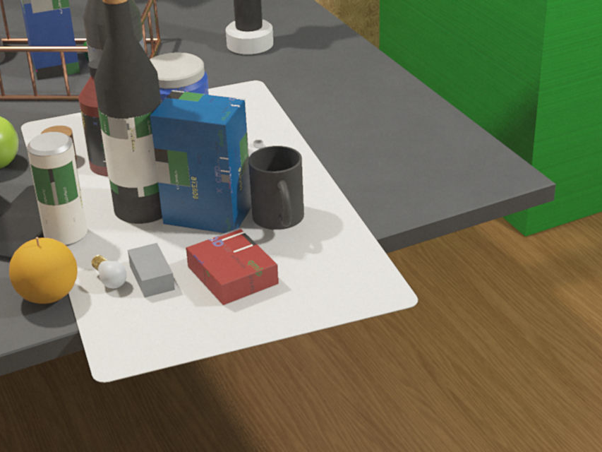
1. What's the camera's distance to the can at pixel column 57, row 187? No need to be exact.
133 centimeters
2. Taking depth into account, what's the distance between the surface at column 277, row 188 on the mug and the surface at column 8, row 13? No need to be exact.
87 centimeters
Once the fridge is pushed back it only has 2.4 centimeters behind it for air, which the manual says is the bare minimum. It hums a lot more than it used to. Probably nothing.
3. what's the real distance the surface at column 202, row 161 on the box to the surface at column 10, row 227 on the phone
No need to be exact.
26 centimeters
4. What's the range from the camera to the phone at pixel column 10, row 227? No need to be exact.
140 centimeters
